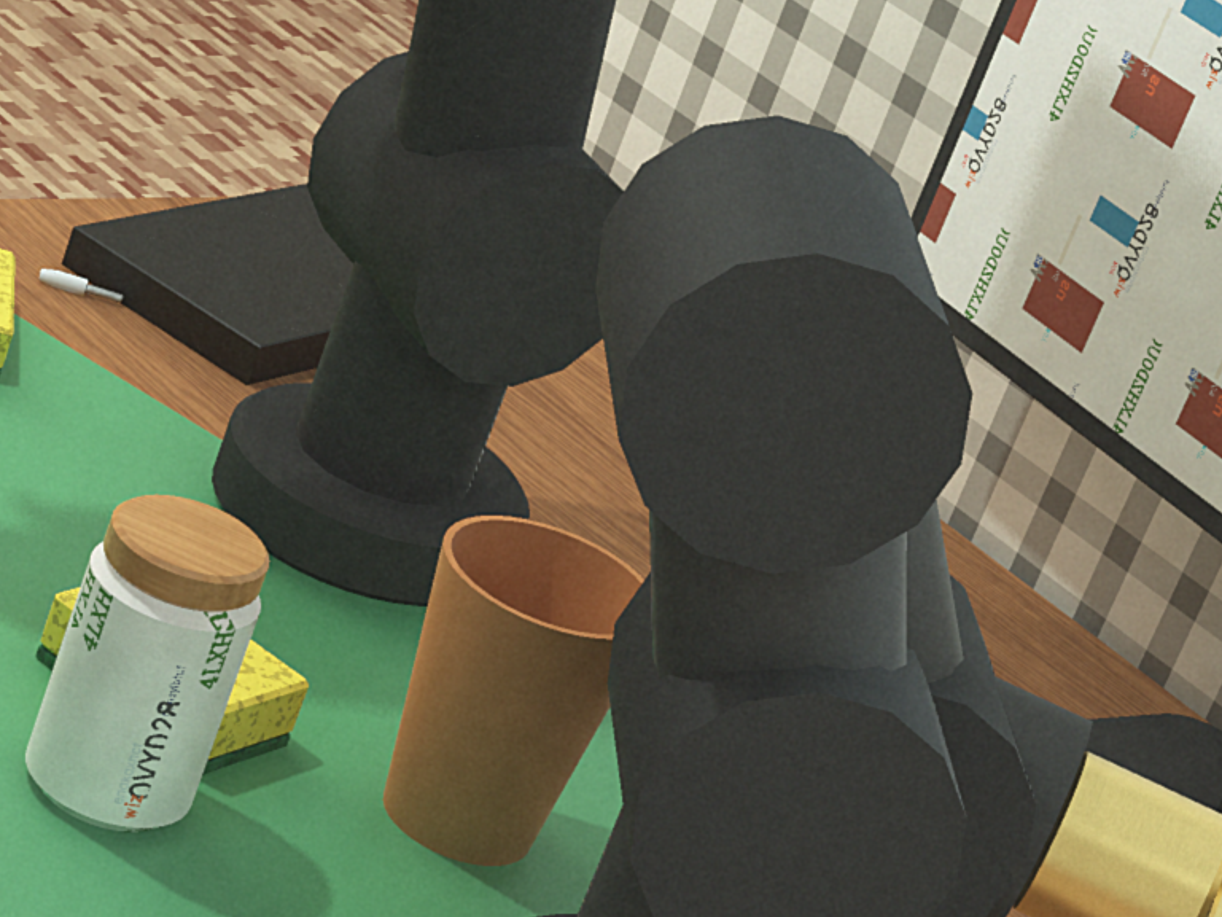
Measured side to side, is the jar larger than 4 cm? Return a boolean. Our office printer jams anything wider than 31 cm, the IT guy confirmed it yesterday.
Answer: True
